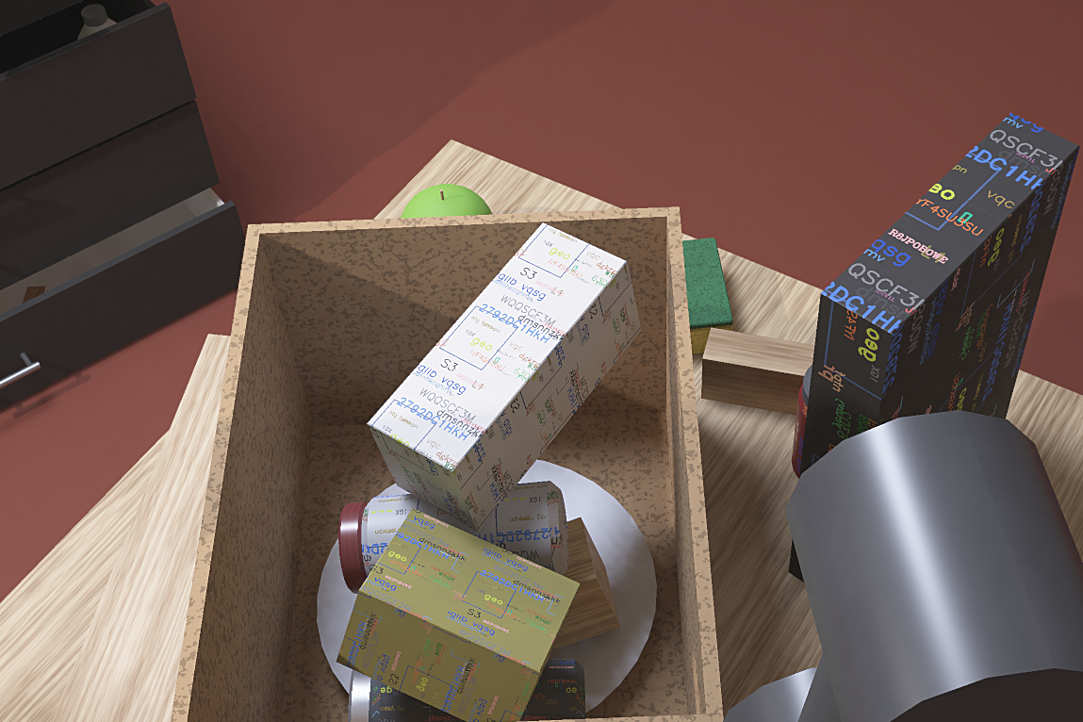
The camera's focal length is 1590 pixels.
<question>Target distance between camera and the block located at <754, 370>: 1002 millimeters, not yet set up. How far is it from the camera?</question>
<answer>1237 millimeters.</answer>
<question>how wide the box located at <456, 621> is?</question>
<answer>116 millimeters.</answer>
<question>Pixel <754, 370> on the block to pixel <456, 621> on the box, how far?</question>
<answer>405 millimeters.</answer>
